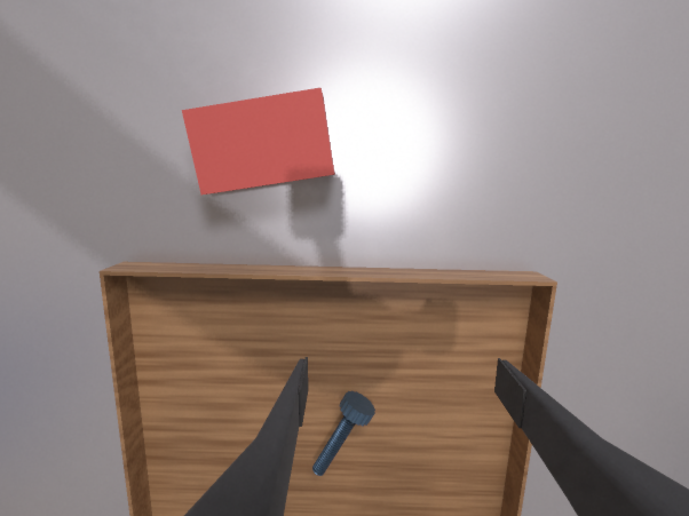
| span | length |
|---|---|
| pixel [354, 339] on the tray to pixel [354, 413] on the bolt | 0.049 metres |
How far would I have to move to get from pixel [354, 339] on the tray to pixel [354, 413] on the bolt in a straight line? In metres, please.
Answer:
According to the information above, 0.049 metres.
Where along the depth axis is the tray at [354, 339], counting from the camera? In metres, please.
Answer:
The camera is 0.263 metres from the tray at [354, 339].
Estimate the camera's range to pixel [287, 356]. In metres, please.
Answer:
0.266 metres from the camera.
